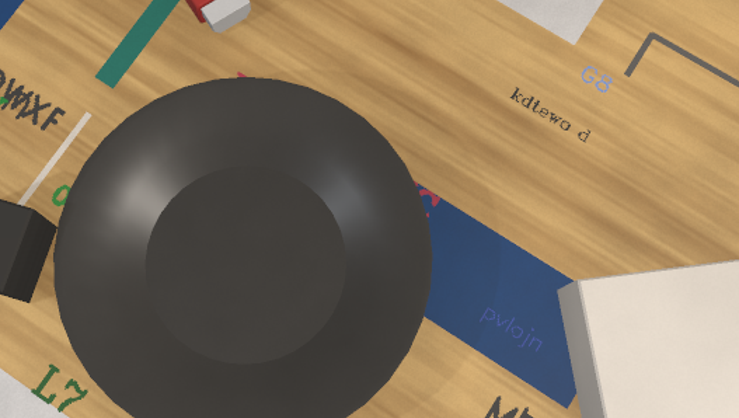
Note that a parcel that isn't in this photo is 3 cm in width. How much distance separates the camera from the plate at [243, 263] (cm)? Around 33 cm
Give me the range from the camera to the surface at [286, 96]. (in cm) Around 33.2 cm
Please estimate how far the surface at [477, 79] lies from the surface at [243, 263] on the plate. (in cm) Around 12.4 cm
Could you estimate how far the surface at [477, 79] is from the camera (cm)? Around 36 cm
